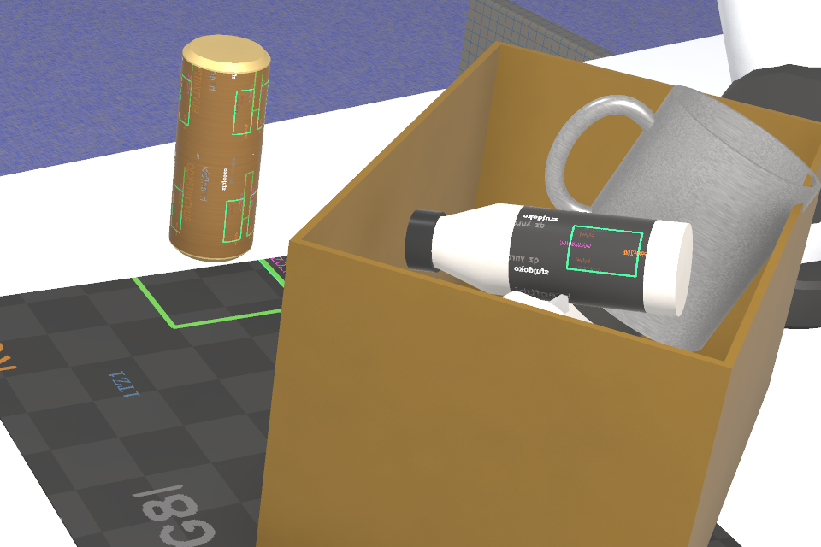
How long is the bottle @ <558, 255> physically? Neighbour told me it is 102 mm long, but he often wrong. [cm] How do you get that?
Depth ≈ 86.7 cm
Endpoints: (405, 238), (690, 270)
Span in pixels = √((690 − 405)² + (270 − 238)²) = 287 px
Focal length ≈ 1810 px
Physical span = depth × span in pixels / focal length = 86.7 × 287 / 1810 = 13.7 cm
